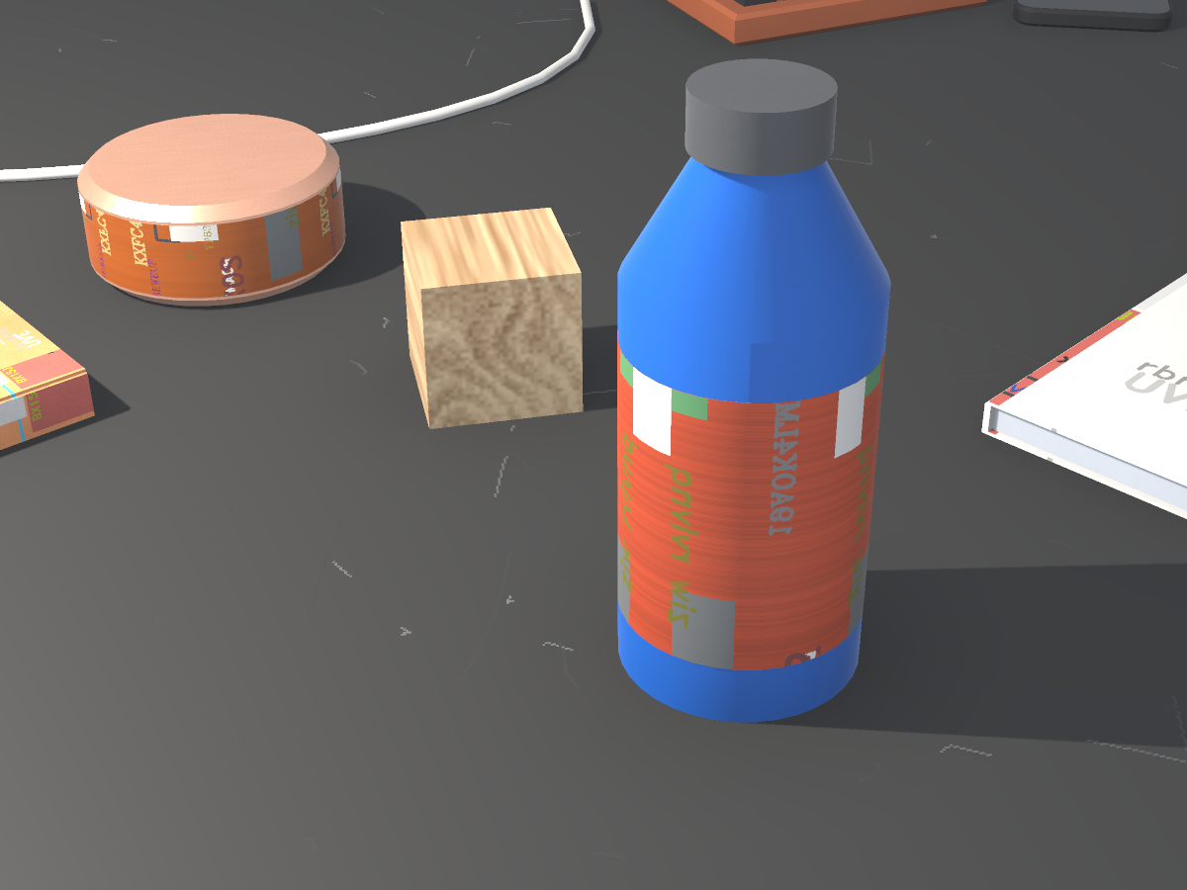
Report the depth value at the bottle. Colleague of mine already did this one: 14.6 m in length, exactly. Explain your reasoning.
14.6 m can't be right, so I'll go by the picture.
Real size: about 14.6 cm
Edge pixels: (747, 721), (758, 60)
Size in pixels = sqrt((758 - 747)^2 + (721 - 60)^2) = 661 px
Focal length: about 1850 px
Depth = focal length * real size / size in pixels = 1850 * 14.6 / 661 = 40.9 cm
